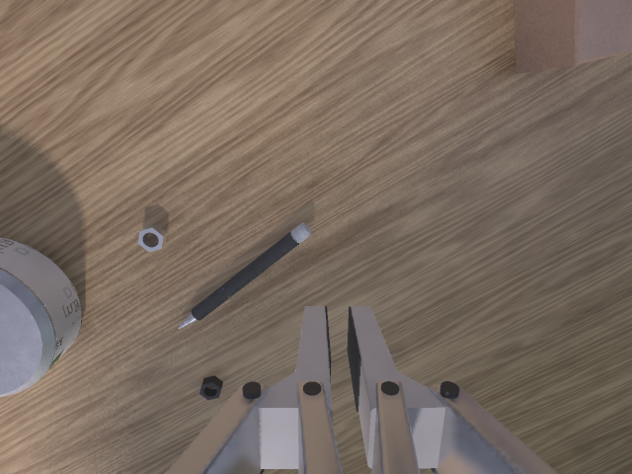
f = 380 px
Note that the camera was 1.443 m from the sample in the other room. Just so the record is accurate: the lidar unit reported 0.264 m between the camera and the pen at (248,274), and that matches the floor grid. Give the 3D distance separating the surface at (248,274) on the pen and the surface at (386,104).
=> 0.147 m
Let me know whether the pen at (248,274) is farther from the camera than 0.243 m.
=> yep
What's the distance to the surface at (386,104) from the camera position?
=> 0.242 m
